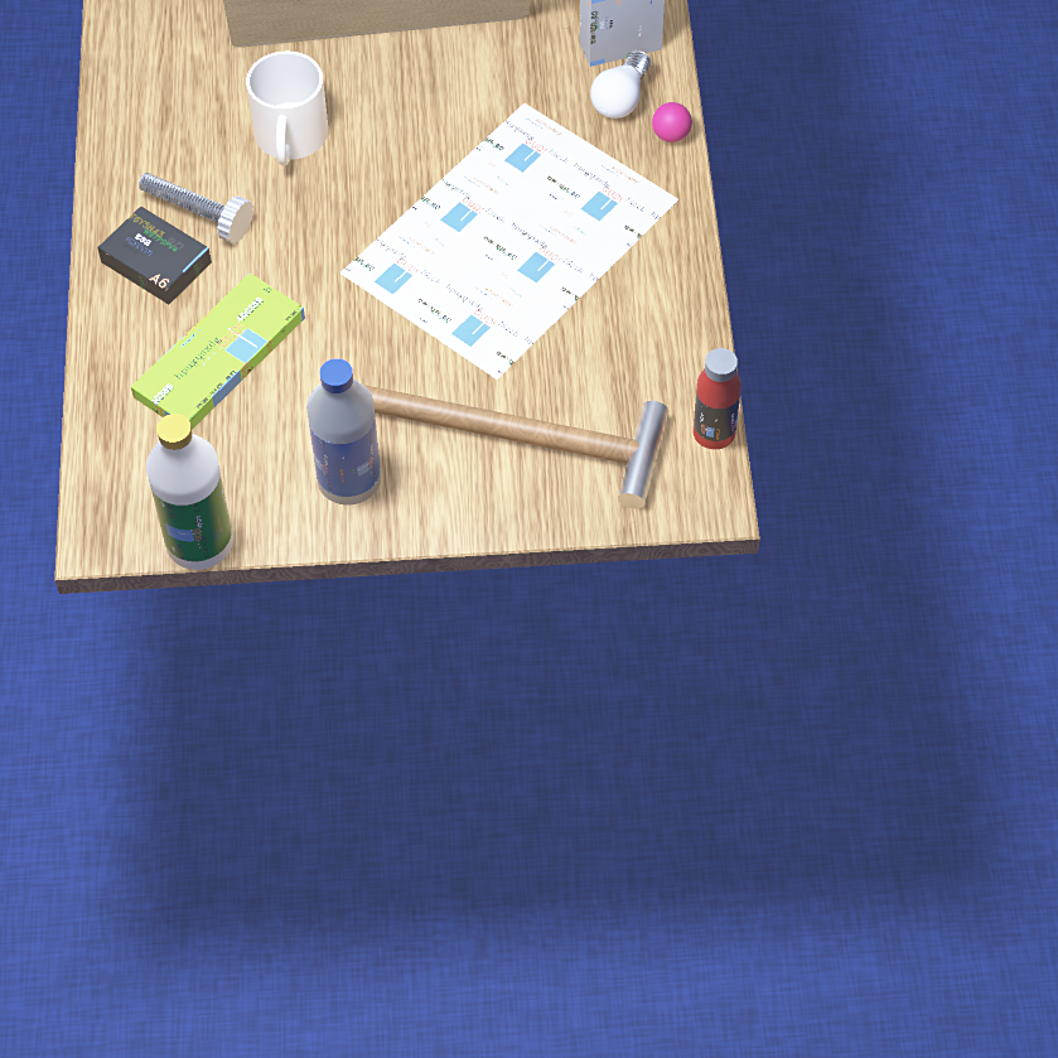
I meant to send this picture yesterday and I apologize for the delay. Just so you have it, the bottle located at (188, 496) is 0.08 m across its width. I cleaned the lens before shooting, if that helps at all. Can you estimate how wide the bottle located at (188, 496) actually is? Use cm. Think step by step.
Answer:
True span = 8.0 cm (your figure)
No estimate is needed, so the answer is 8.0 cm.
